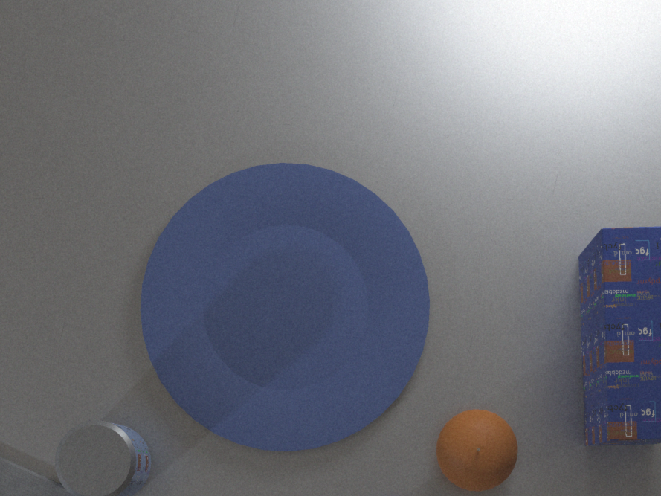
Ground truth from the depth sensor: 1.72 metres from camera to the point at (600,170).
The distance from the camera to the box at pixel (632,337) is 1.52 metres.
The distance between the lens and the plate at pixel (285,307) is 1.71 metres.
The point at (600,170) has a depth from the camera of 1.72 metres.
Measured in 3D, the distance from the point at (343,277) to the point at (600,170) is 0.22 metres.
